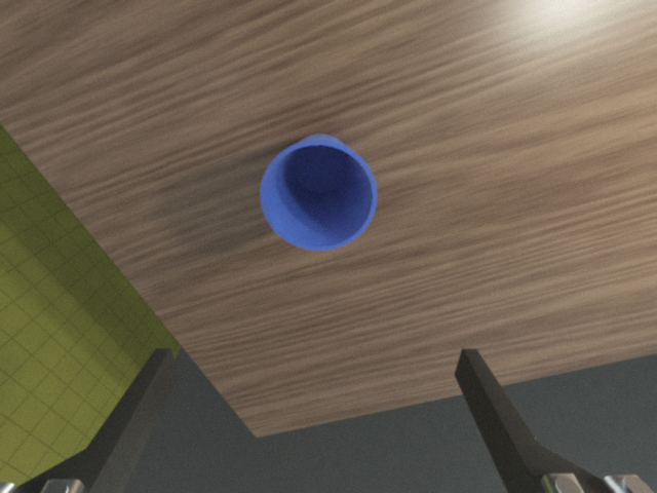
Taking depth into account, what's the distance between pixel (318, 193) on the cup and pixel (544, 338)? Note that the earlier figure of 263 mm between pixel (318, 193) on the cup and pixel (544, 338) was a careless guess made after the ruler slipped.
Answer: ~337 mm
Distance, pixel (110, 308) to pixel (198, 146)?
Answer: ~517 mm
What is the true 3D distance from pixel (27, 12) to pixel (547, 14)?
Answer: ~377 mm
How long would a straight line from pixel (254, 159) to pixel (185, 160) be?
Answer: ~61 mm
